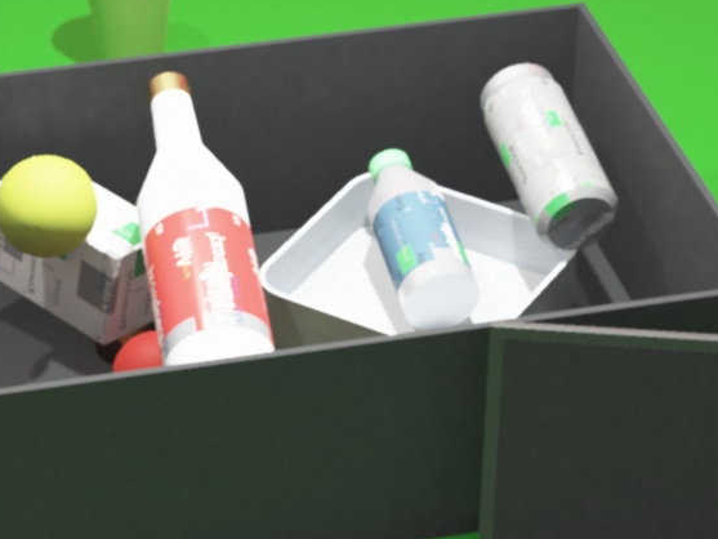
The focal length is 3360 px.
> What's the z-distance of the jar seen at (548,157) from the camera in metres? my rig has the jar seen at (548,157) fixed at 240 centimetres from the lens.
2.4 m.
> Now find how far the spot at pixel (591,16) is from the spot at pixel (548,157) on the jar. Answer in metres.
0.17 m.
